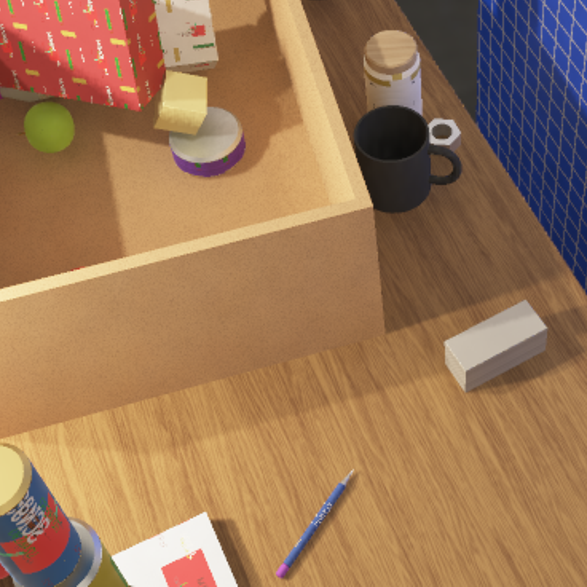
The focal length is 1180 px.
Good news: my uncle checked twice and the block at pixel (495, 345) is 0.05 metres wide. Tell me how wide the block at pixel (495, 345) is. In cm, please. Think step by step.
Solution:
Actual size = 5.0 cm (from the question)
There's nothing to calculate: the width is 5.0 cm.
